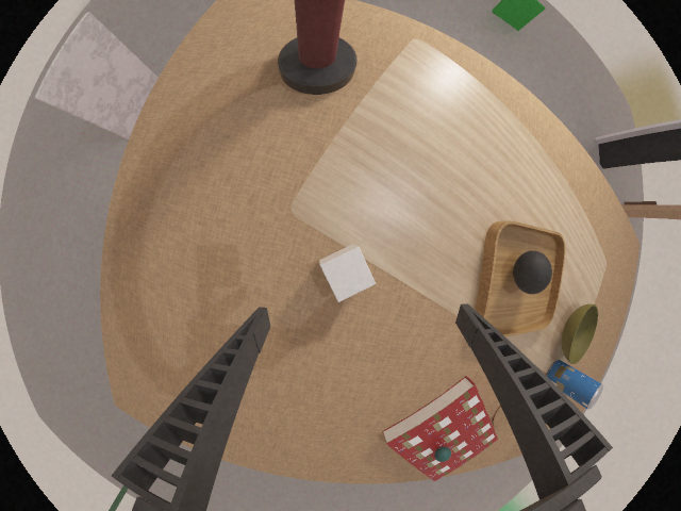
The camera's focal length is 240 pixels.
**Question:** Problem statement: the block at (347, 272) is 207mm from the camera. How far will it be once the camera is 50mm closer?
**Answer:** Going by the figure you gave, it's 157mm.

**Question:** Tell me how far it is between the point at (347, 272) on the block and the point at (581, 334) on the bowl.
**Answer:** Straight line: 537mm.

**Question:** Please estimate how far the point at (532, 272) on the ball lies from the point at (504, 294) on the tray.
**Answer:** It comes to 60mm.

